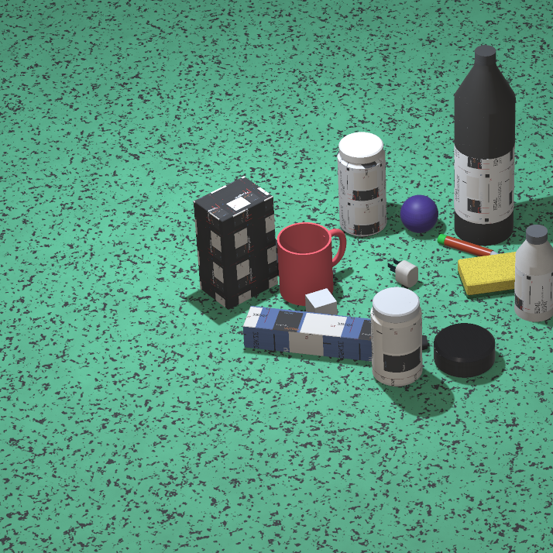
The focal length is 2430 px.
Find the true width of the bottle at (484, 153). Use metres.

Width-wise, the bottle at (484, 153) comes in at 0.09 m.

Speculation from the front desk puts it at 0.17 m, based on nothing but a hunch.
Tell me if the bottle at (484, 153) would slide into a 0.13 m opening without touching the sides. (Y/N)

Y.

